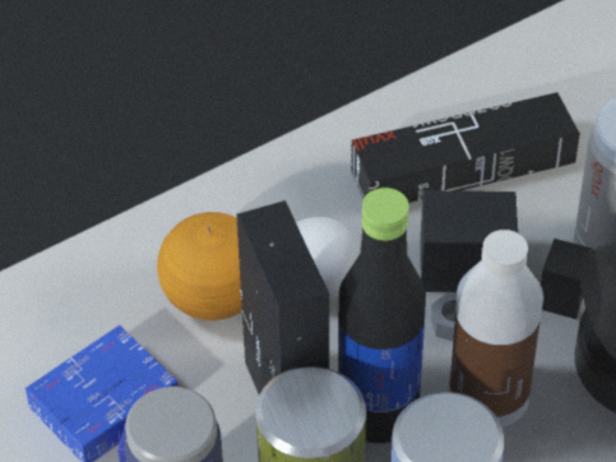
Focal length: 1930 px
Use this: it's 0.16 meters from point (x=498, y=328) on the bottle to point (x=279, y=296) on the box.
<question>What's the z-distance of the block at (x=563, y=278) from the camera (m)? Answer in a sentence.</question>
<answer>The camera is 1.47 meters from the block at (x=563, y=278).</answer>
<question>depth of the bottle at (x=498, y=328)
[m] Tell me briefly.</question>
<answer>Depth: 1.34 meters.</answer>
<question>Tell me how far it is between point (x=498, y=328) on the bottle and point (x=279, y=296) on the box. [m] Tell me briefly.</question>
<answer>Straight line: 0.16 meters.</answer>
